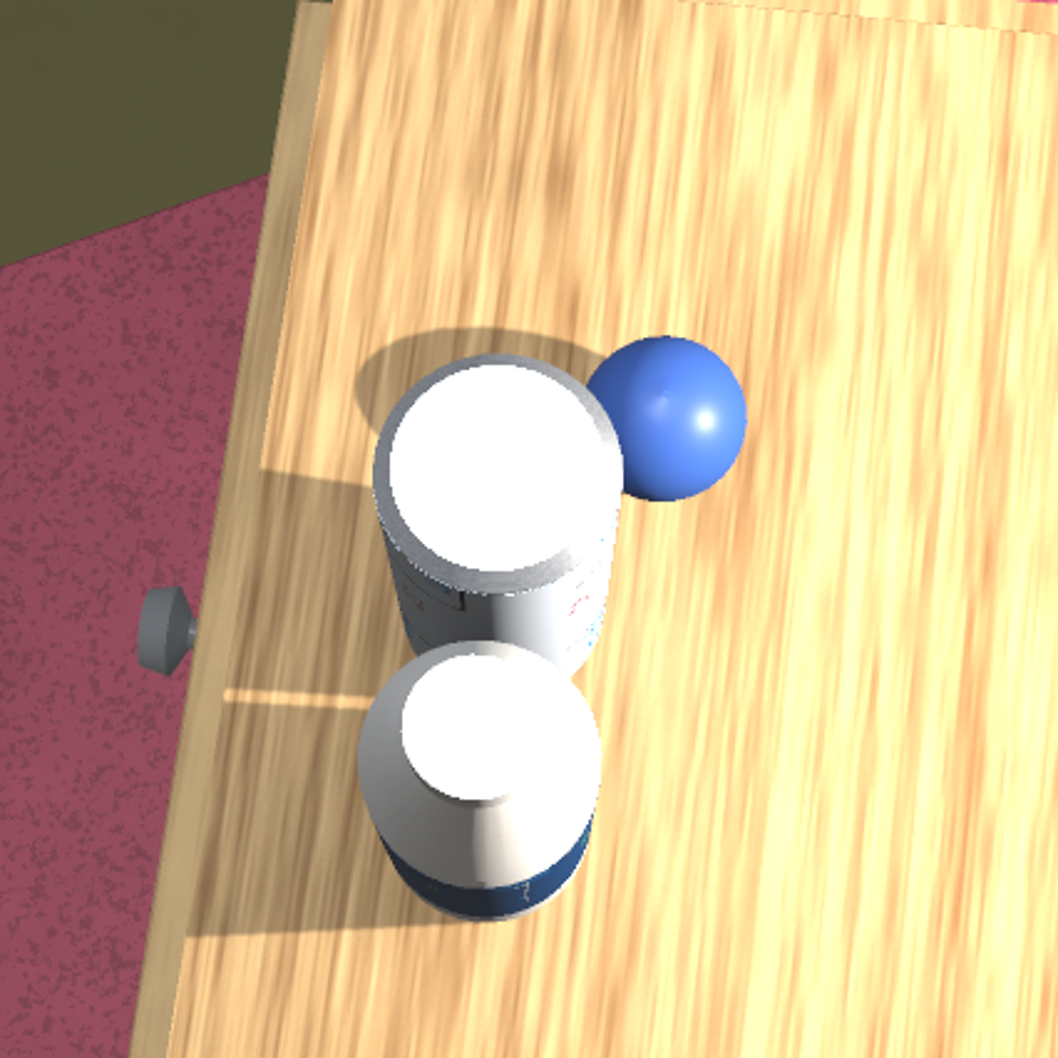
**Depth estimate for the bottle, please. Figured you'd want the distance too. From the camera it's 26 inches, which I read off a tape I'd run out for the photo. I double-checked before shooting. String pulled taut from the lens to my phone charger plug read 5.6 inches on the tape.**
26 inches.

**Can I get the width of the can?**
2.7 inches

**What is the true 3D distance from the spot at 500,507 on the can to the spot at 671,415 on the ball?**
I get 5.8 inches.

